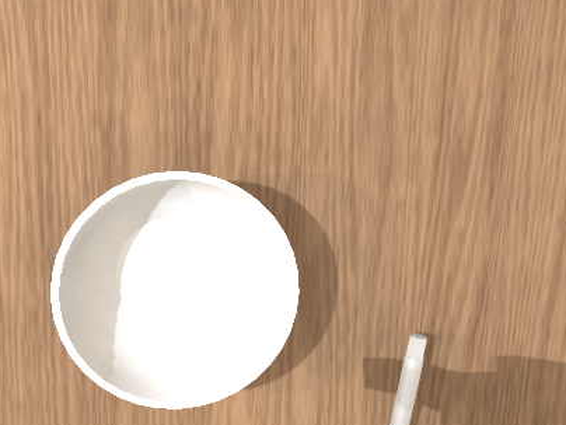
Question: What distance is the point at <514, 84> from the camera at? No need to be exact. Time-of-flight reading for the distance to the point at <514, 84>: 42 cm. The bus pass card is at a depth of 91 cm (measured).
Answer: 42 cm

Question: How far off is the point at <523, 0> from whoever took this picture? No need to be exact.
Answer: 41 cm

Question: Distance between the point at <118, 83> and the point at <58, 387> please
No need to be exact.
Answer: 18 cm

